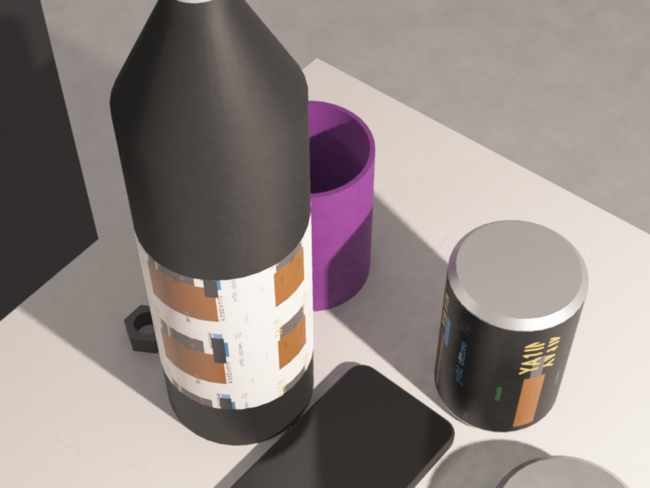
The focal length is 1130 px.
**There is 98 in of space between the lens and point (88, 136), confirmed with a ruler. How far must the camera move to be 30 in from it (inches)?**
68 in.

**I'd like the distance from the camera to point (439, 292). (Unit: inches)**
36.6 in.

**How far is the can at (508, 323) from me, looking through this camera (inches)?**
29.1 in.

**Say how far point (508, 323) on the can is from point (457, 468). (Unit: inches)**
5.6 in.

